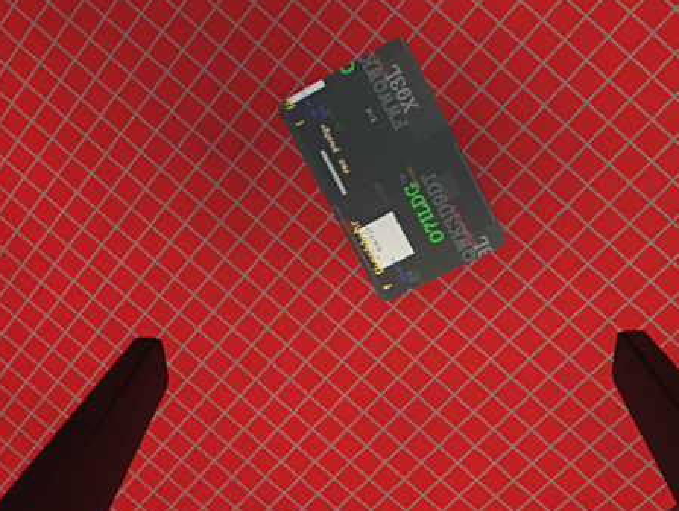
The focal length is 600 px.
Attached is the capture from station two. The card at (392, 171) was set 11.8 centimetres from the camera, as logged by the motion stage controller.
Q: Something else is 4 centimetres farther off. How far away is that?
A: That comes to 15.8 centimetres.
